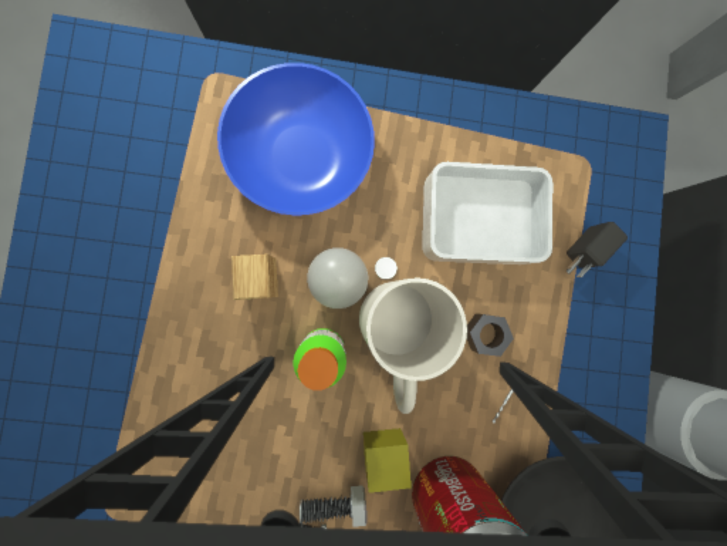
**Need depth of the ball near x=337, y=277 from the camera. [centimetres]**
30.2 centimeters from the camera.

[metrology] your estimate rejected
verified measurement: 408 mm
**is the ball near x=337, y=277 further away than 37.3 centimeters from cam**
Yes.

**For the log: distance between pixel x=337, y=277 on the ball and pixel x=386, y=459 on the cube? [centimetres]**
It comes to 22.8 centimeters.

